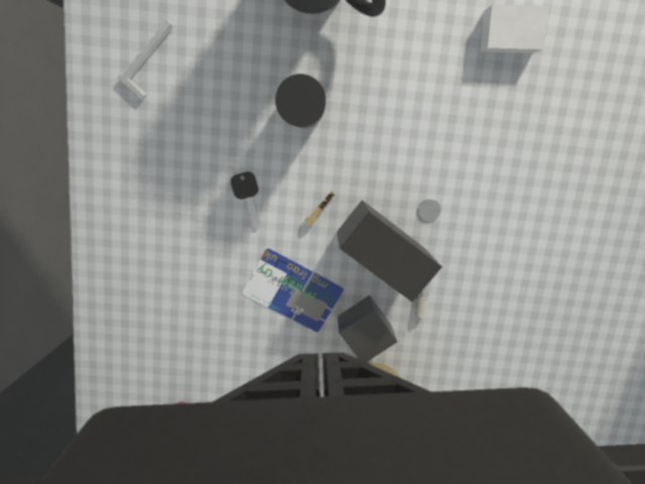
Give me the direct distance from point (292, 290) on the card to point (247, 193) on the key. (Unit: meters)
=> 0.104 m
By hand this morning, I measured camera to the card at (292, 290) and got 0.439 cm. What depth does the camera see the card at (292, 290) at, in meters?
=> That 0.439 cm doesn't fit this picture. I'd estimate 0.439 m.
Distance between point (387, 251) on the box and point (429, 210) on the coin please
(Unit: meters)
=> 0.083 m
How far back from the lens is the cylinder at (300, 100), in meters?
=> 0.334 m
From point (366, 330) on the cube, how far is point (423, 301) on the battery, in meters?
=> 0.067 m
